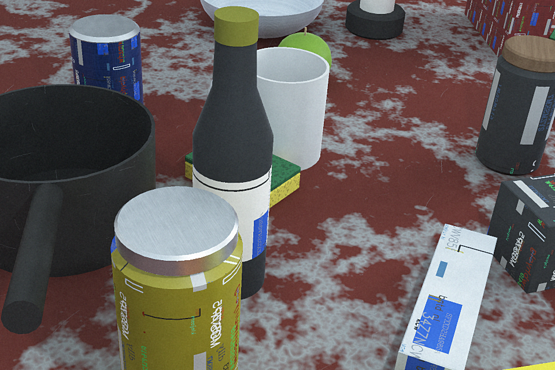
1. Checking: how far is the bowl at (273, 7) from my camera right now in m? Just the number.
1.127
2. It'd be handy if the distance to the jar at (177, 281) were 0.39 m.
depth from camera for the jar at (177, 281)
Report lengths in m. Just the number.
0.409
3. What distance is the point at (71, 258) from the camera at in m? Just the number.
0.59
